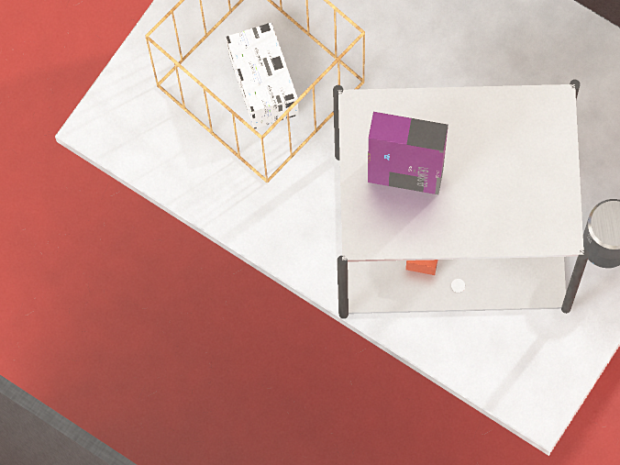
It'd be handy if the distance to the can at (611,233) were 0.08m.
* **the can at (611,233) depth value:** 3.45m
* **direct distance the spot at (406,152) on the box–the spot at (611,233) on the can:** 0.45m
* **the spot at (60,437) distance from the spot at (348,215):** 0.52m
